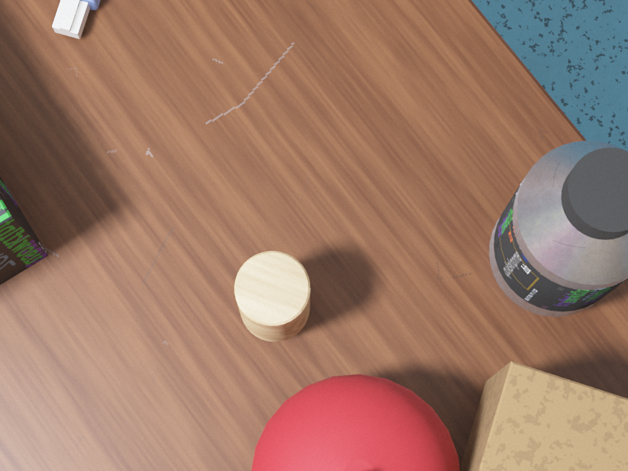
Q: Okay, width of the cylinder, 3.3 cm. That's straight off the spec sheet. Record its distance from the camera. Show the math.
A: Actual span = 3.3 cm, as given
Endpoints: (235, 296), (309, 296)
Span in the image = 309 − 235 = 74 px
Focal length ≈ 1360 px
Distance = focal length × actual span ÷ span in the image = 1360 × 3.3 ÷ 74 = 60.6 cm
